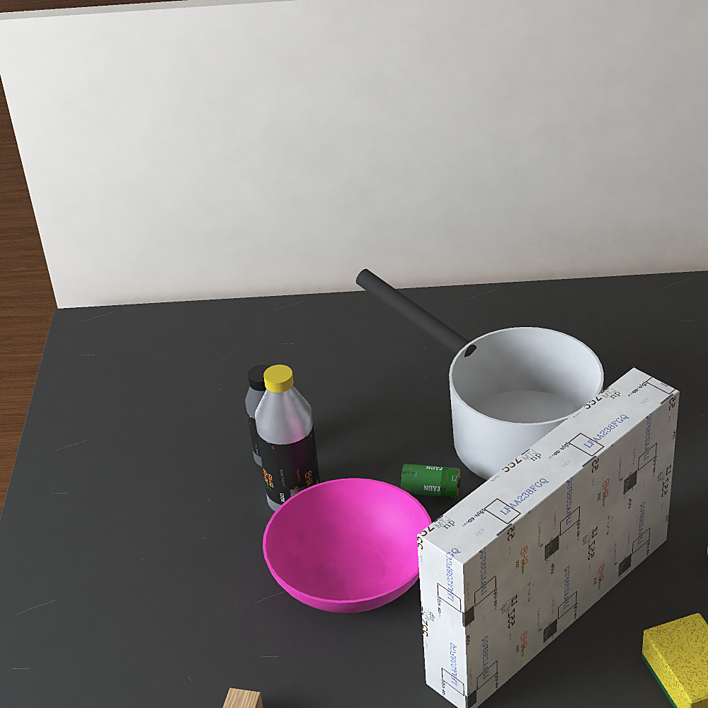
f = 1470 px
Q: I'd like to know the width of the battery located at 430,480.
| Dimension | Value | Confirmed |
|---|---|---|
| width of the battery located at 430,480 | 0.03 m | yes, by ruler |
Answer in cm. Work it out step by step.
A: Actual size = 3.0 cm, as given
No estimate is needed, so the answer is 3.0 cm.
